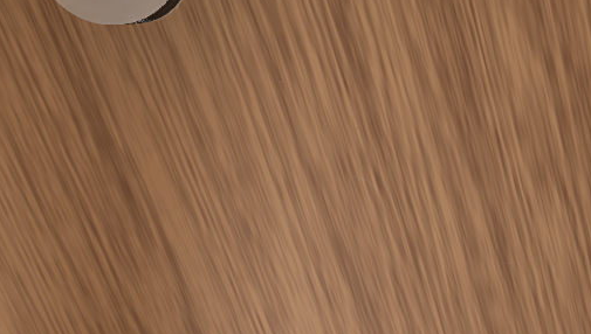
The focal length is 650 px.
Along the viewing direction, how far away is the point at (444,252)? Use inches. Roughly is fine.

about 18 inches

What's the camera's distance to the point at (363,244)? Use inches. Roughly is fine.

about 18 inches

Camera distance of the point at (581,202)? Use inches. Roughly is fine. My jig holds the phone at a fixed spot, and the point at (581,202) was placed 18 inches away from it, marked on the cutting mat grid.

18 inches

